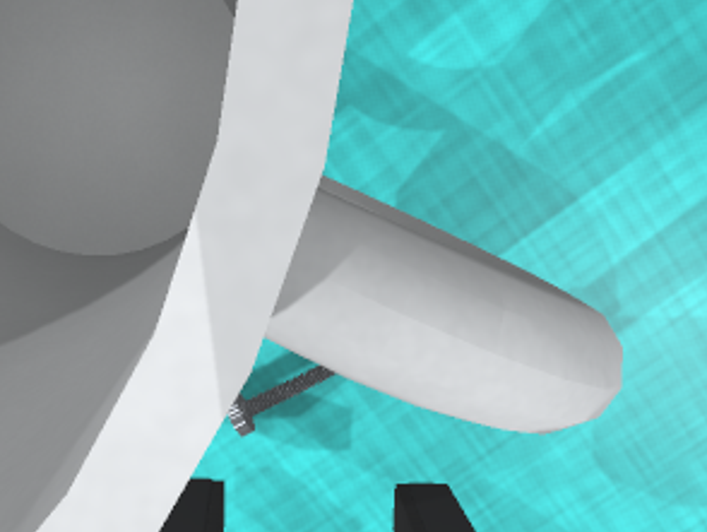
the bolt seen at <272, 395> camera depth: 0.13 meters.
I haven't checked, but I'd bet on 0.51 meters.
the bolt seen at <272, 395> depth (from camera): 0.13 meters.
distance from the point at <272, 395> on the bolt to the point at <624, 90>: 0.1 meters.
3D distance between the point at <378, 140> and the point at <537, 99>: 0.03 meters.
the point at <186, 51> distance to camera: 0.11 meters.
